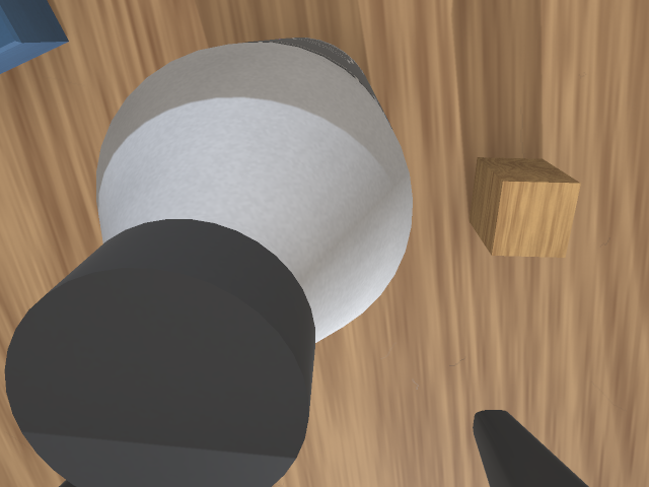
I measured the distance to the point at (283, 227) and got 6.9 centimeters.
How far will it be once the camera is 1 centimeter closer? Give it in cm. That comes to 5.9 centimeters.
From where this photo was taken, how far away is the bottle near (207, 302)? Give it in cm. 4.7 centimeters from the camera.
